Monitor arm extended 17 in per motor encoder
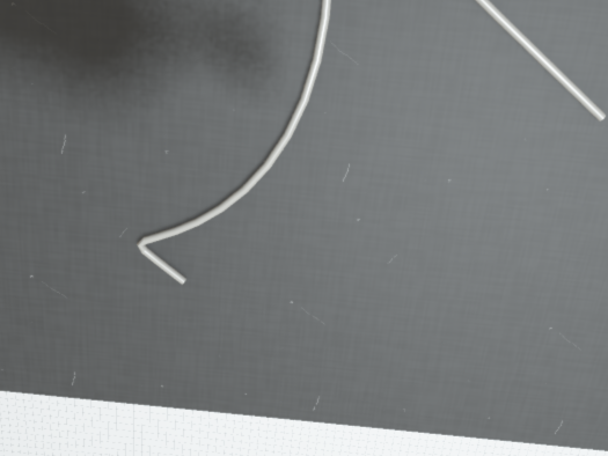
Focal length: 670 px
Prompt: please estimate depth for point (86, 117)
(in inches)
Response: Roughly 13.9 in from the viewpoint.

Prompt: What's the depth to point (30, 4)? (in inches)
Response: That's 13 in.

